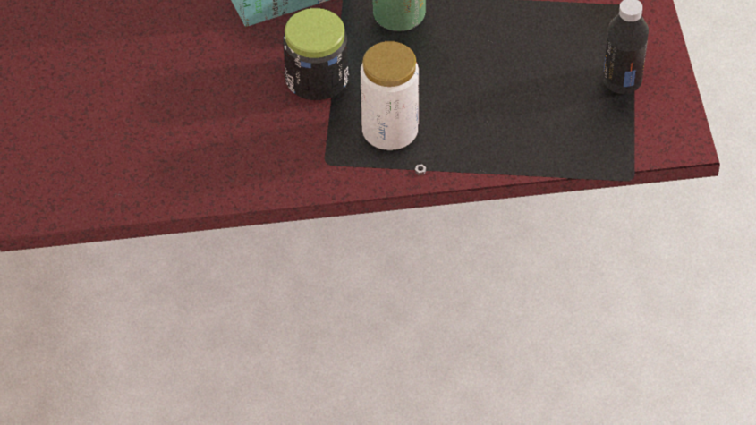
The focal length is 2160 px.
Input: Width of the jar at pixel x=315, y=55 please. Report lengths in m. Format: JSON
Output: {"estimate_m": 0.08}
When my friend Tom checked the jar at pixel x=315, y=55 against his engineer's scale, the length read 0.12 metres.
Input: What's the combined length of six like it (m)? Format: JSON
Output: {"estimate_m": 0.72}
